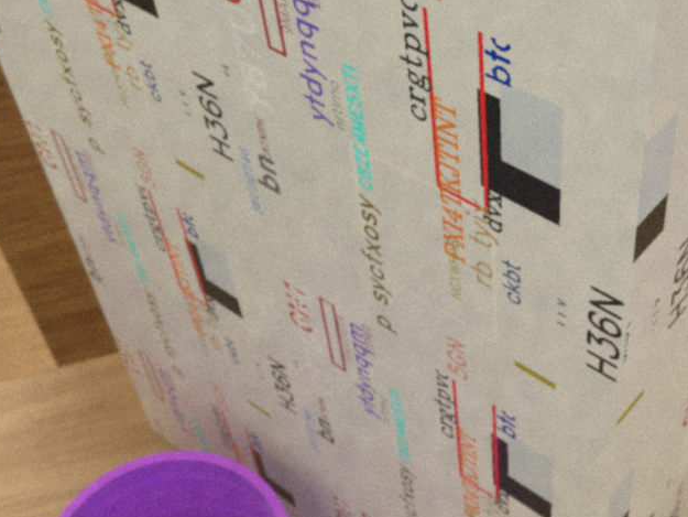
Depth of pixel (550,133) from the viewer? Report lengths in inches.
7.5 inches

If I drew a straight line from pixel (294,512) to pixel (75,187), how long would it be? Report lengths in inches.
5.2 inches

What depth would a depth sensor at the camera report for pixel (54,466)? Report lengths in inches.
18 inches

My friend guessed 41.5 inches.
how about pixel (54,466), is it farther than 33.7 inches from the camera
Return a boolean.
false

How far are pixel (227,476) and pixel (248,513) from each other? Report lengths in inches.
0.8 inches

